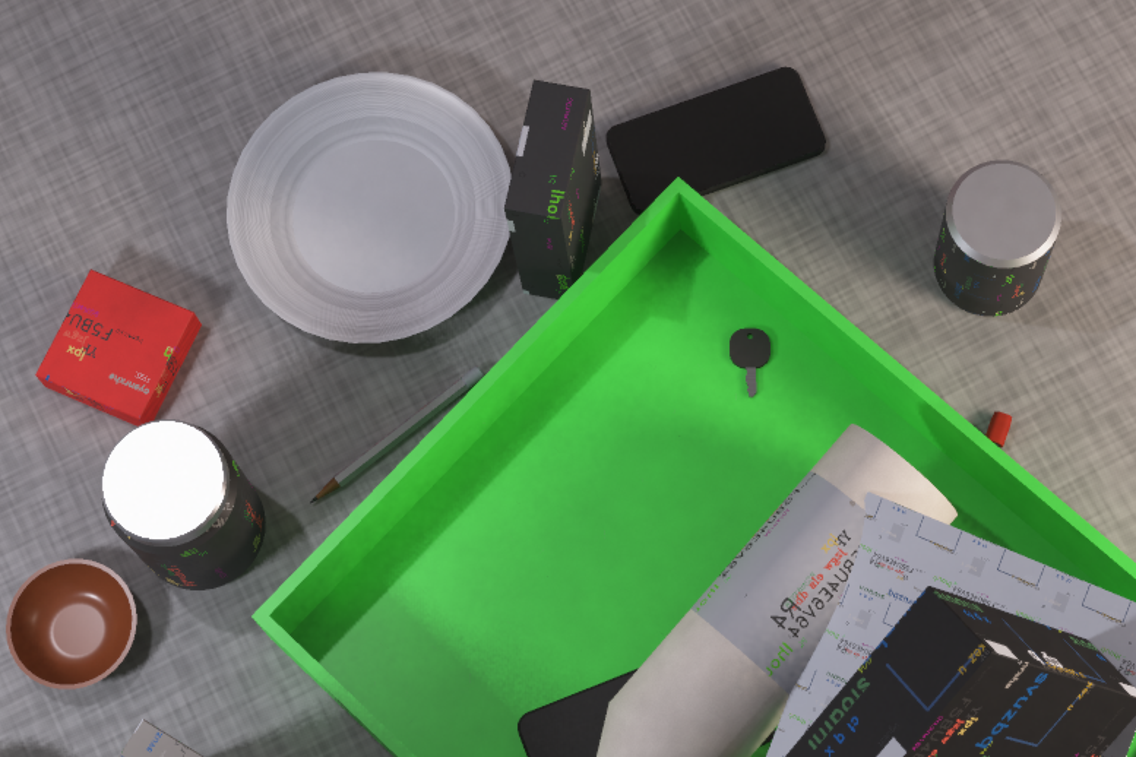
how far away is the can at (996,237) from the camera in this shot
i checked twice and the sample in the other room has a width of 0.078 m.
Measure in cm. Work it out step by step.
Real size ≈ 7.0 cm
Edges: (943, 220), (1049, 255)
Size in the image = √((1049 − 943)² + (255 − 220)²) = 112 px
Focal length ≈ 2610 px
Depth = focal length × real size / size in the image = 2610 × 7.0 / 112 = 163.1 cm
